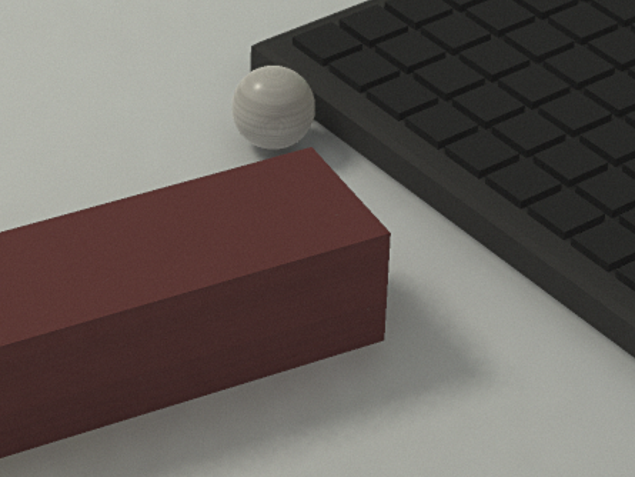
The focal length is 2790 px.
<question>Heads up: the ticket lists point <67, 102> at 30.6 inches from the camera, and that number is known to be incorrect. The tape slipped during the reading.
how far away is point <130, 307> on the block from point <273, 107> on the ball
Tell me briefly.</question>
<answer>About 5.2 inches, straight-line.</answer>
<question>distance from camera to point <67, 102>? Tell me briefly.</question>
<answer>Roughly 35.1 inches from the viewpoint.</answer>
